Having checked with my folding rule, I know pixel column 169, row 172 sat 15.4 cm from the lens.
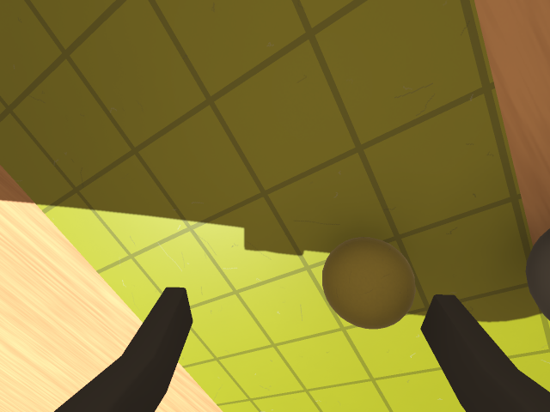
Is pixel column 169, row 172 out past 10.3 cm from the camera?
yes
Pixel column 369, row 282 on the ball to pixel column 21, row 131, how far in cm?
I get 22.1 cm.
